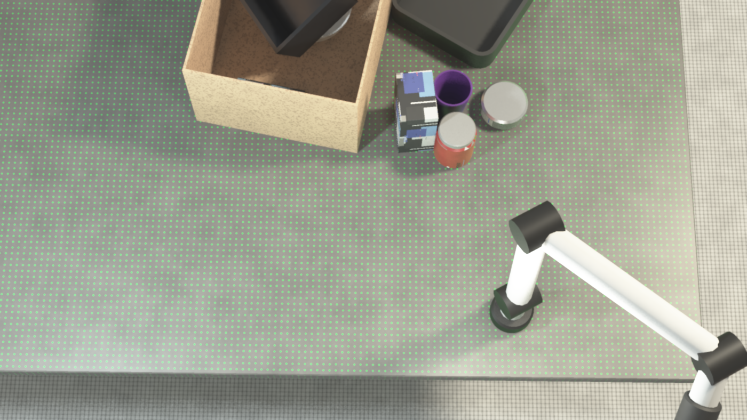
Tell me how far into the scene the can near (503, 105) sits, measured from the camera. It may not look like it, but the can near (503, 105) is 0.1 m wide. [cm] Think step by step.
Real span ~ 10.0 cm (from the question)
Opposite edges: (481, 97), (525, 112)
Span in the image = sqrt((525 - 481)**2 + (112 - 97)**2) = 46 px
Focal length ~ 1350 px
Depth = focal length * real span / span in the image = 1350 * 10.0 / 46 = 293.5 cm
